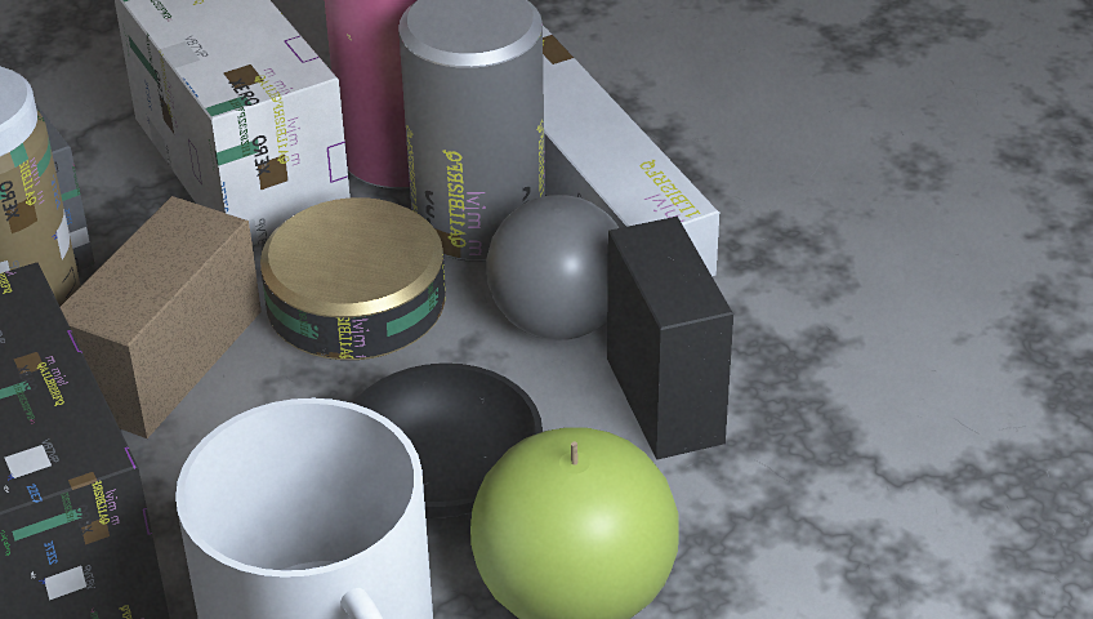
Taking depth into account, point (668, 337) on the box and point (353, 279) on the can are 6.5 in apart.
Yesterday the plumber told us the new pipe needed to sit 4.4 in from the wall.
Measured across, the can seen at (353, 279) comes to 3.3 in.
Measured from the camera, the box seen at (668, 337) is 33.4 in away.
